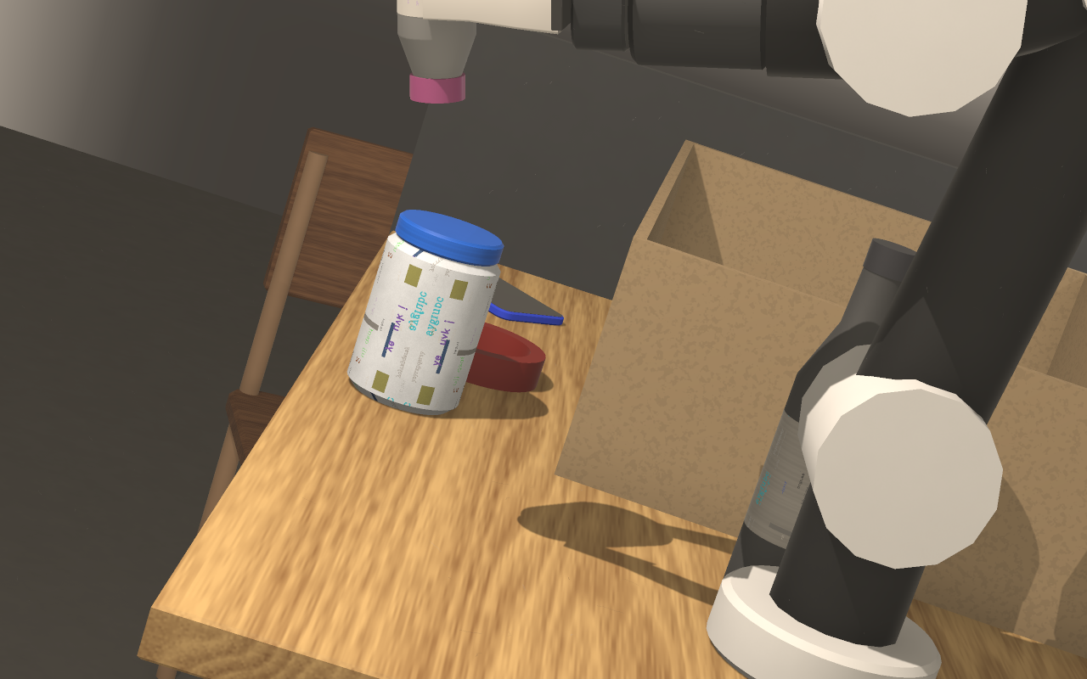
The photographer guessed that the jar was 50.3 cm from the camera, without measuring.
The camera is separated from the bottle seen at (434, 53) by 106.1 cm.
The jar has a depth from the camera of 135.3 cm.
